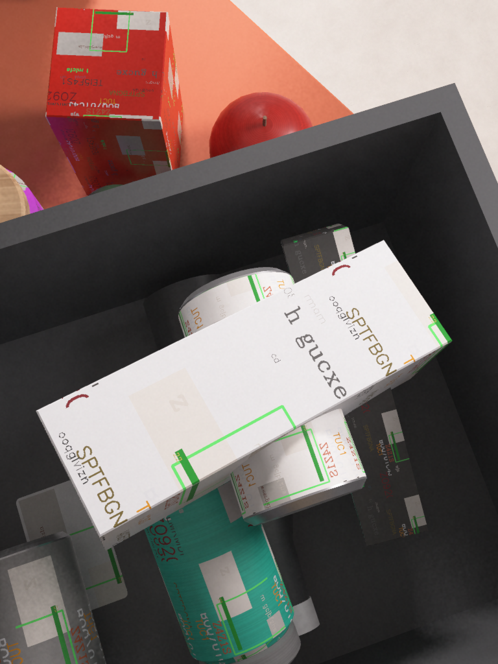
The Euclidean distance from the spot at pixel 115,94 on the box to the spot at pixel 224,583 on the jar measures 29 centimeters.
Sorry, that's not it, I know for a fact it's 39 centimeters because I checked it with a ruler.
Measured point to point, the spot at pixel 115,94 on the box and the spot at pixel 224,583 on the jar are 39 centimeters apart.
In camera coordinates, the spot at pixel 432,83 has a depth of 171 centimeters.
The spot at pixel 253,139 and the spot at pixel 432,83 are 117 centimeters apart.
